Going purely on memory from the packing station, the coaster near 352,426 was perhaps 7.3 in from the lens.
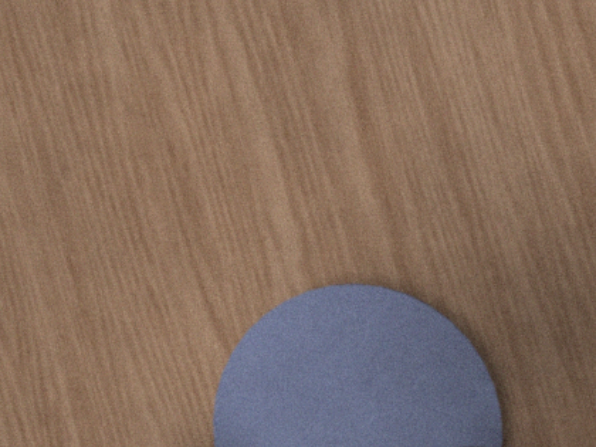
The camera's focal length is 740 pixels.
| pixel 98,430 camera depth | 10.9 in |
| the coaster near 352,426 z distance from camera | 10 in |
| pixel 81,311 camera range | 11 in |
